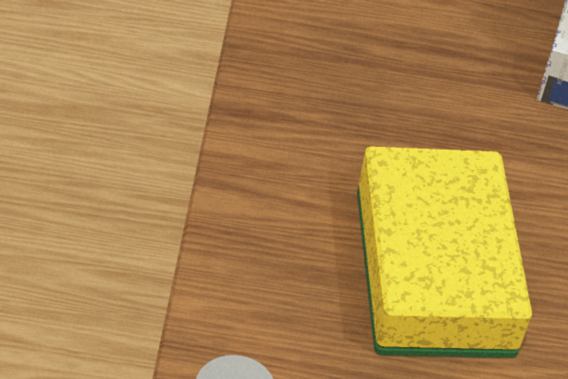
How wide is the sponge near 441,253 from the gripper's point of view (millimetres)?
about 74 mm
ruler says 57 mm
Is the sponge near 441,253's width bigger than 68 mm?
no
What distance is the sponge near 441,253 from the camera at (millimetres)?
about 579 mm
